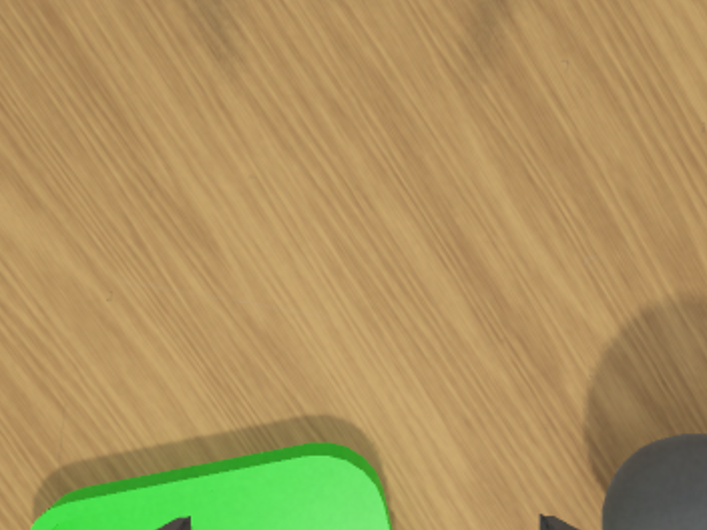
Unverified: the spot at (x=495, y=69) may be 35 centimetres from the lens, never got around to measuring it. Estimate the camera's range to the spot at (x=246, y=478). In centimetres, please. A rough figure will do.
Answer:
Looks like 26 centimetres.
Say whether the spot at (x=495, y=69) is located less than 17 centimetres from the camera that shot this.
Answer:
No
